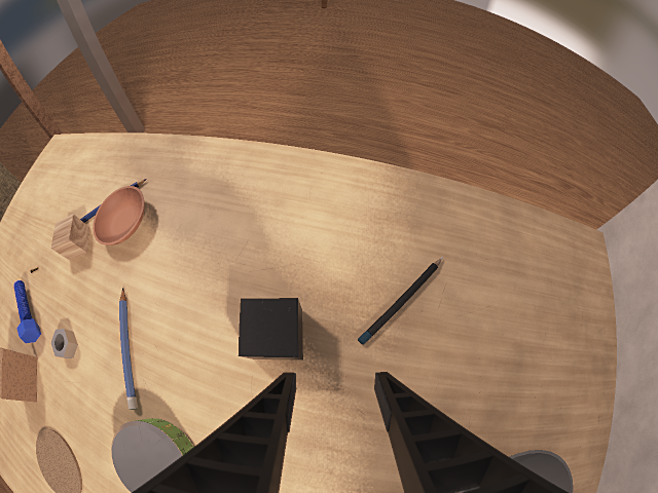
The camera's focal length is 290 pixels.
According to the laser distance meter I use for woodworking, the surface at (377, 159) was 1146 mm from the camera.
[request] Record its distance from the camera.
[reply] The scene depth at the surface at (377, 159) is 1146 mm.
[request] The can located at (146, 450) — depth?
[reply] The z-distance from the camera to the can located at (146, 450) is 161 mm.
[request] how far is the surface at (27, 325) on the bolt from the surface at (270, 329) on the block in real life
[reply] The vector from the surface at (270, 329) on the block to the surface at (27, 325) on the bolt has a length of 336 mm.
